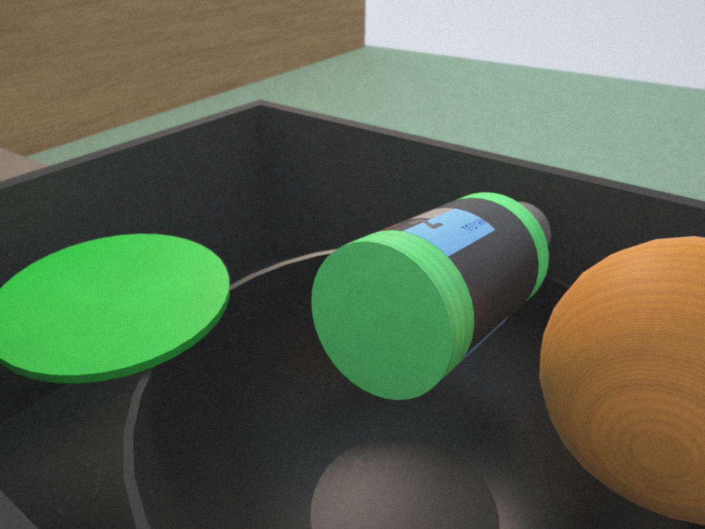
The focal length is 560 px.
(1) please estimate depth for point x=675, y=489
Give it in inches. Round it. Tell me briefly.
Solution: The depth of point x=675, y=489 is 5 inches.
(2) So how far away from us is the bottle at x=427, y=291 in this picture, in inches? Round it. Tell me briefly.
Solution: The z-distance from the camera to the bottle at x=427, y=291 is 6 inches.
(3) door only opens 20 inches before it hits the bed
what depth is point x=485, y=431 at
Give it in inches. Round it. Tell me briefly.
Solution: Relative to the camera, point x=485, y=431 sits at a depth of 11 inches.
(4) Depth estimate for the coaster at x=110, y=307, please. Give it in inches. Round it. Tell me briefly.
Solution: The camera is separated from the coaster at x=110, y=307 by 9 inches.
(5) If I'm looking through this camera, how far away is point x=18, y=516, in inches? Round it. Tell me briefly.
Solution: Along the camera's viewing axis, point x=18, y=516 is 4 inches out.
